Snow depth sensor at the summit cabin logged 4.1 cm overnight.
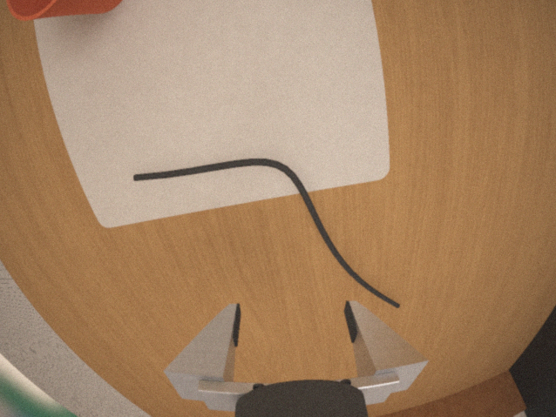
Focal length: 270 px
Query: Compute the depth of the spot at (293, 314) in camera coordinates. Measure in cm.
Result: 33.9 cm
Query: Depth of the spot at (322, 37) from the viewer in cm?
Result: 18.7 cm
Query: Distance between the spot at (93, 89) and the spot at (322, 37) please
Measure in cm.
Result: 21 cm
